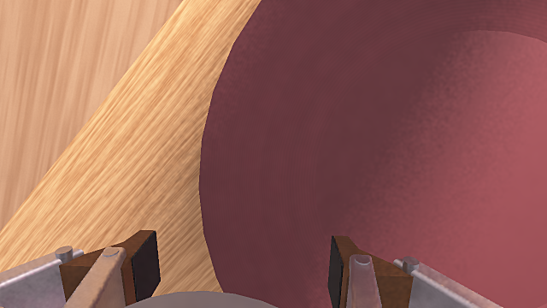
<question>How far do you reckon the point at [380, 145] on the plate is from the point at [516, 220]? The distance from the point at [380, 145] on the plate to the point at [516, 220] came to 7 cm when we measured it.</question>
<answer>7 cm</answer>
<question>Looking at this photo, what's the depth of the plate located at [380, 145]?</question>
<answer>13.2 cm</answer>
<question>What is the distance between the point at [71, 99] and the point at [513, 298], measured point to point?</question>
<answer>24.2 cm</answer>
